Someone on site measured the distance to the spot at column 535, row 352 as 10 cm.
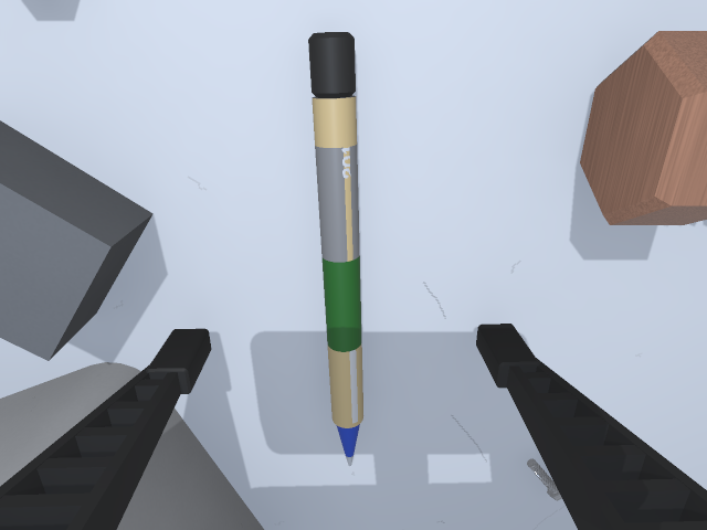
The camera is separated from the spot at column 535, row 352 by 10 cm.
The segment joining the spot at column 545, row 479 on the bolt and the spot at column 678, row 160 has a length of 9 cm.
